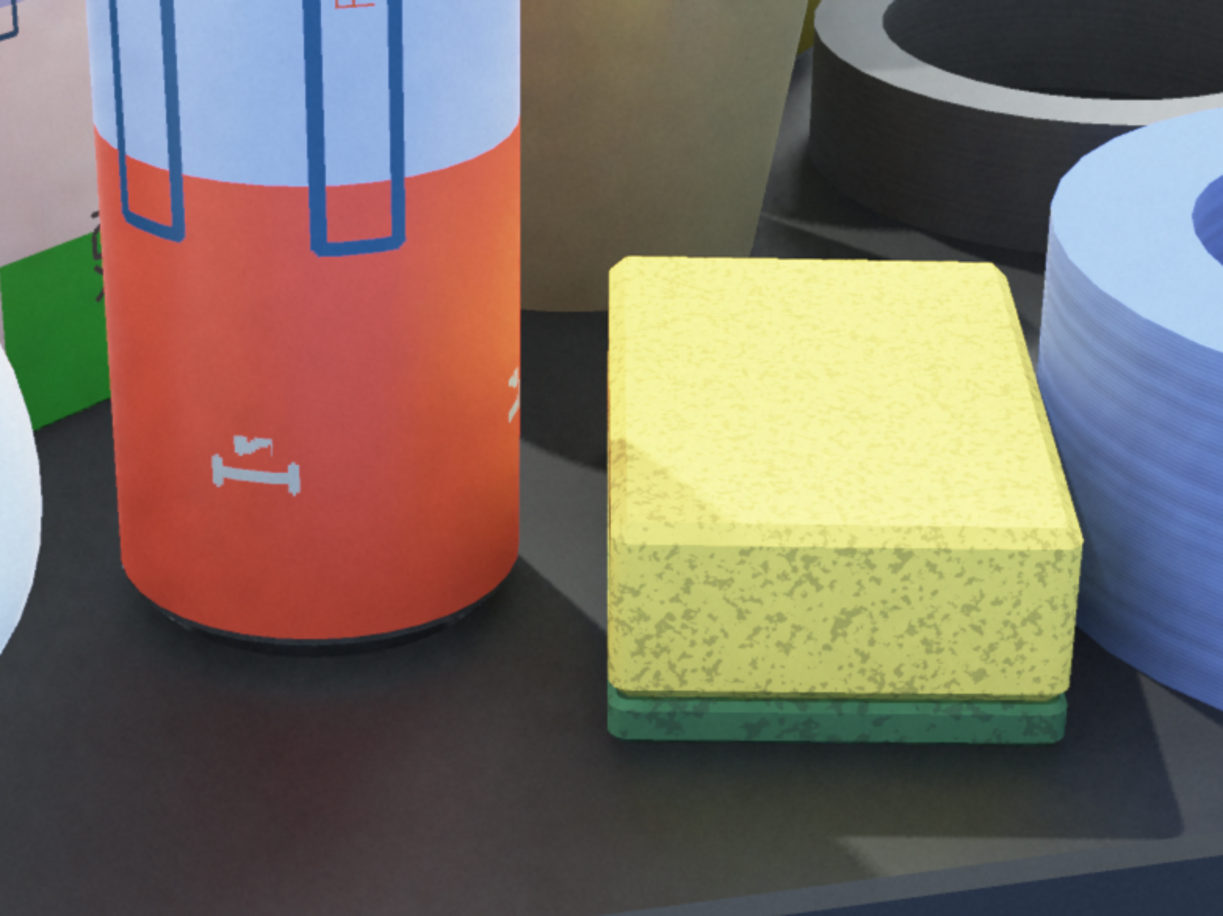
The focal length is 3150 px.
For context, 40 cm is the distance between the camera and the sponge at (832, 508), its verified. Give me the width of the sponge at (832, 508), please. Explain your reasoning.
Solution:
Depth ≈ 40.0 cm (as stated)
Opposite edges: (608, 499), (1072, 504)
Size in the image = √((1072 − 608)² + (504 − 499)²) = 464 px
True size = depth × size in the image ÷ focal length = 40.0 × 464 ÷ 3150 = 5.9 cm
